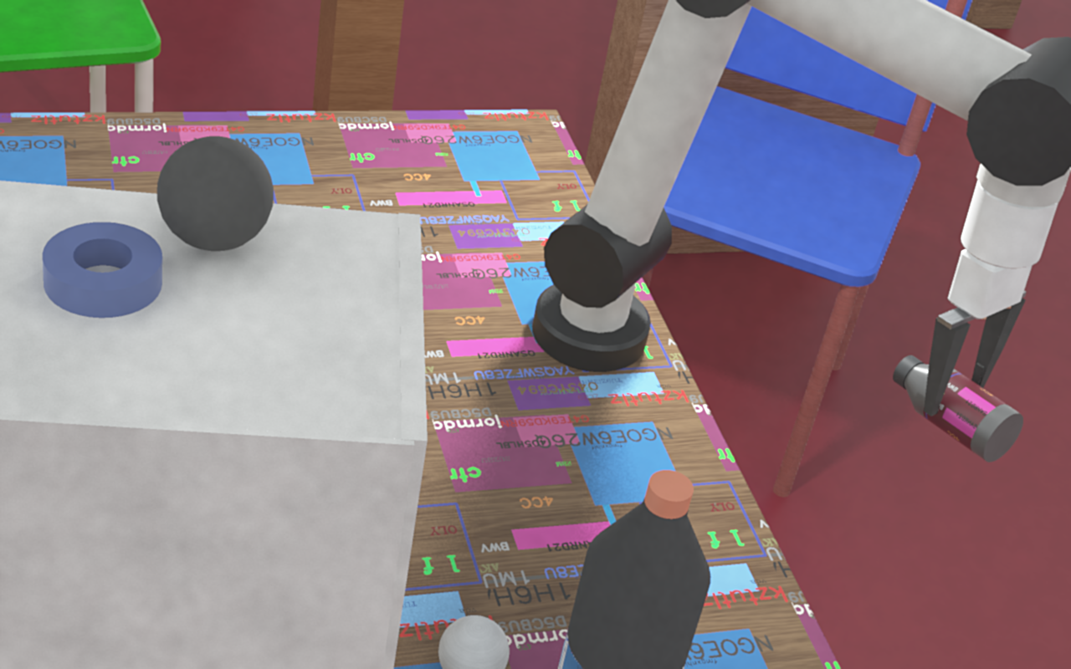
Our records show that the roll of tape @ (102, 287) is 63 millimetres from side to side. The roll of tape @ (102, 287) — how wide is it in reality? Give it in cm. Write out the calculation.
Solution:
Actual size = 6.3 cm (from the question)
No estimate is needed, so the answer is 6.3 cm.
